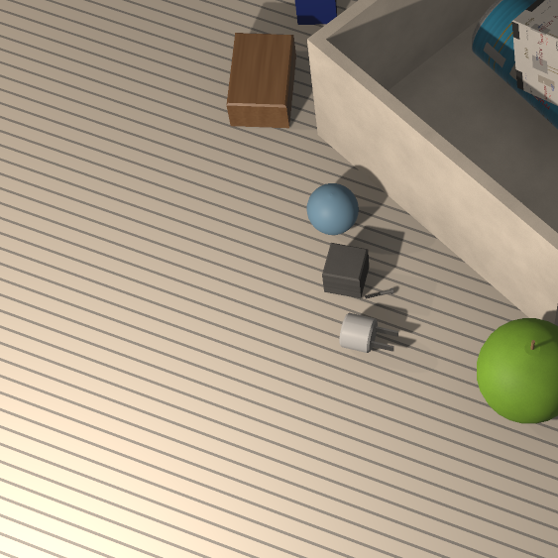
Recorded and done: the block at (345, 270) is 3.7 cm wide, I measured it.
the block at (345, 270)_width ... 3.7 cm
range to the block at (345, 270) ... 132 cm
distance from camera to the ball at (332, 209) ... 133.7 cm
